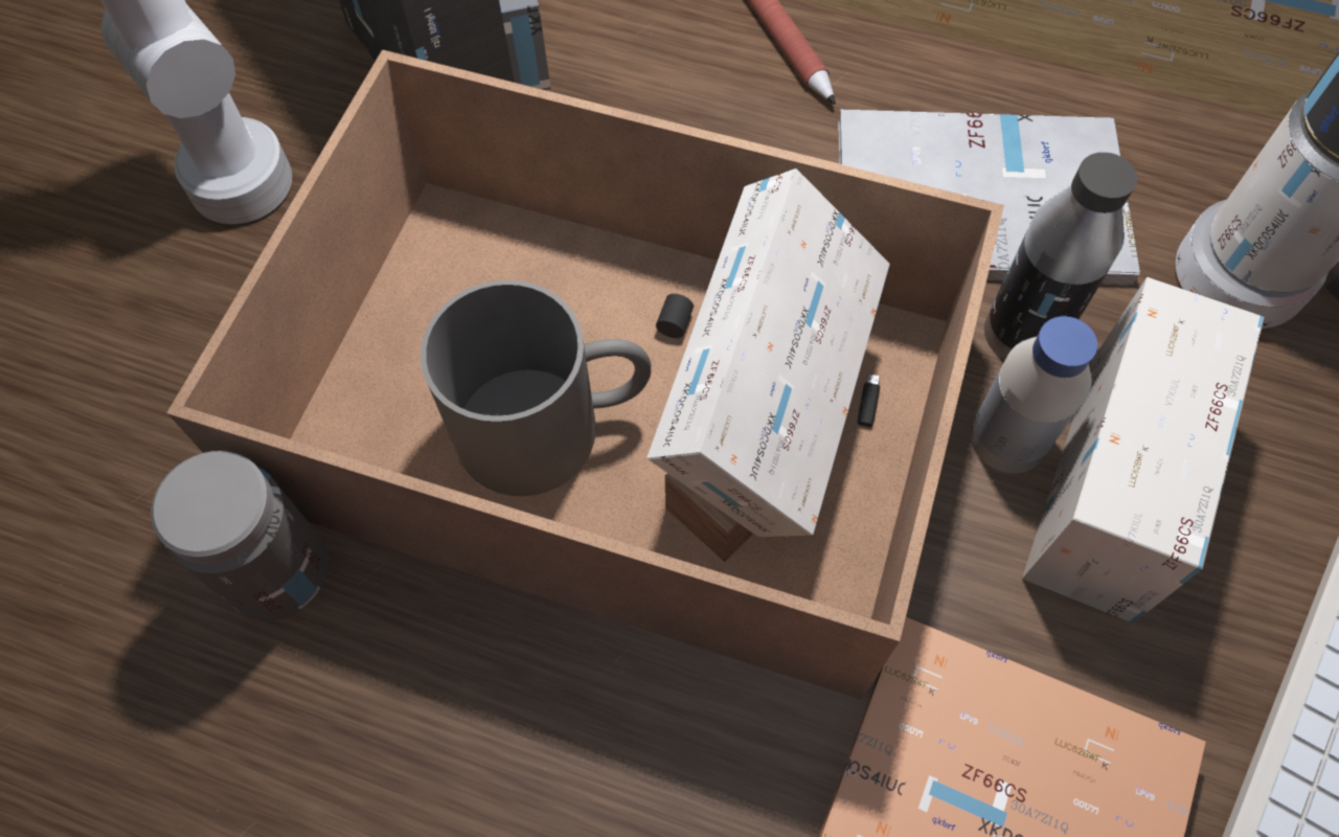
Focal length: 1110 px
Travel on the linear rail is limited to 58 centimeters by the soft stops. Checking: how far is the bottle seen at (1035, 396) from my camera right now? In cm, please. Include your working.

True size ~ 4.6 cm
Endpoints: (1000, 370), (1072, 417)
Size in pixels = sqrt((1072 - 1000)**2 + (417 - 370)**2) = 86 px
Distance = focal length * true size / size in pixels = 1110 * 4.6 / 86 = 59.4 cm
